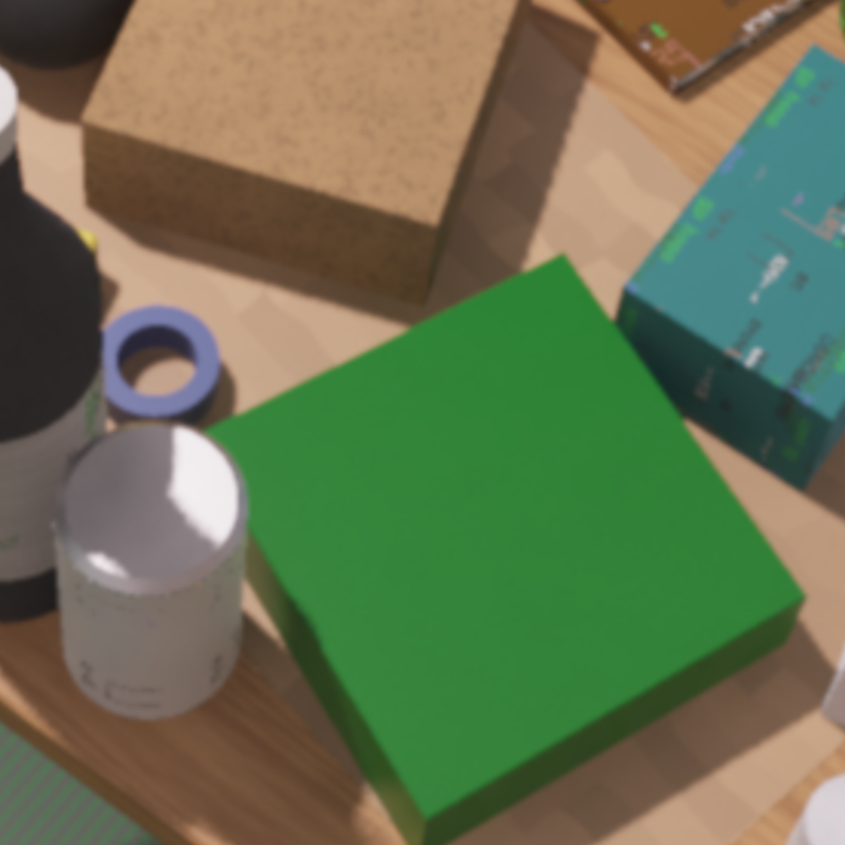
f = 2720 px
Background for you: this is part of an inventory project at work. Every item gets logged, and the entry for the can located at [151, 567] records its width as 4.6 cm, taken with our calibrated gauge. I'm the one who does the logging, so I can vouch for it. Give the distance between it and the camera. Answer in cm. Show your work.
Real size ≈ 4.6 cm (given)
Edge pixels: (59, 569), (243, 569)
Size in pixels = 243 − 59 = 184 px
Distance from the camera = focal length × real size / size in pixels = 2720 × 4.6 / 184 = 68.0 cm
